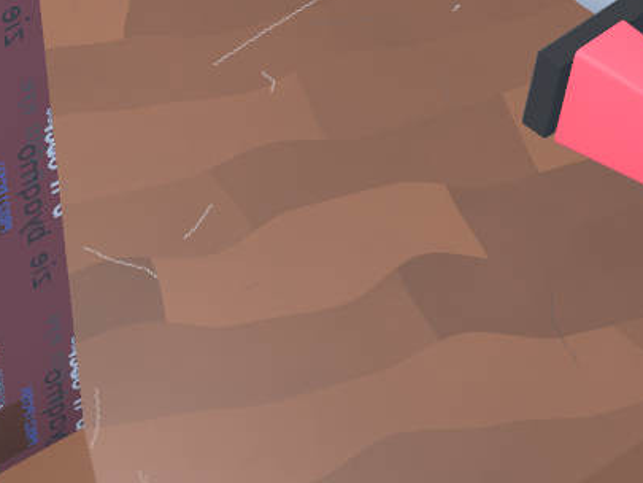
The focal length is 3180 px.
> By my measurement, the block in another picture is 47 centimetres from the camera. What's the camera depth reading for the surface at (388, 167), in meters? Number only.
0.866
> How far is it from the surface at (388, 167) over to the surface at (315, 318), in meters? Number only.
0.057
